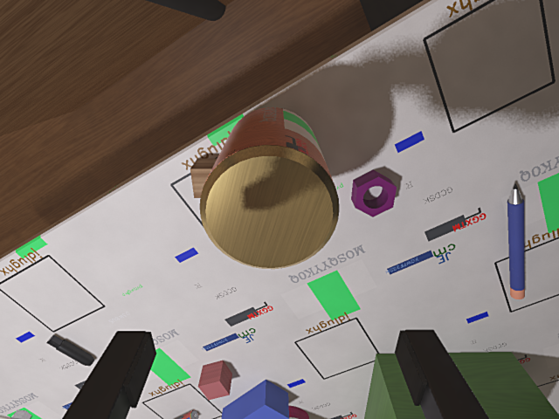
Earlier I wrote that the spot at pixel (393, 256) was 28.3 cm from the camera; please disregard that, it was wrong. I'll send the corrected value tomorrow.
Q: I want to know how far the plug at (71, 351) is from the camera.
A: 35.9 cm
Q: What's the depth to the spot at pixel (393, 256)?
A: 31.4 cm
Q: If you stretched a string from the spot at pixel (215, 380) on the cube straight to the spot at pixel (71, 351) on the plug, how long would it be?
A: 16.4 cm
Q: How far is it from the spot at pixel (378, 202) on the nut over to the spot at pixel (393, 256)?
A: 6.9 cm
